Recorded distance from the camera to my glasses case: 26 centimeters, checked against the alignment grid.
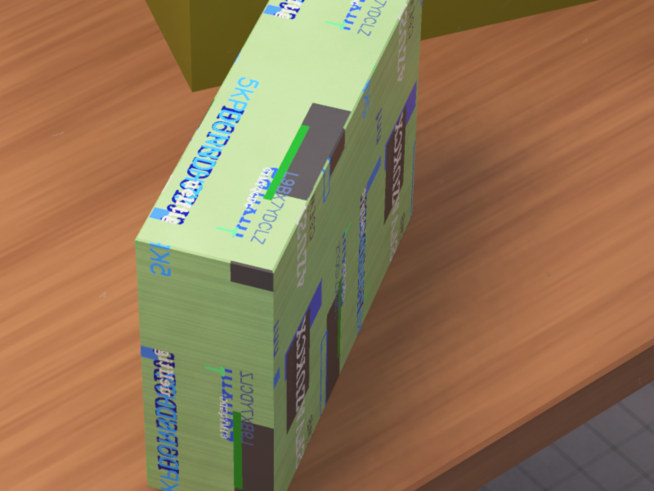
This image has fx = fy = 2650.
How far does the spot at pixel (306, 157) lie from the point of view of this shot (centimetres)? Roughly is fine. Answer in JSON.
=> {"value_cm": 108}
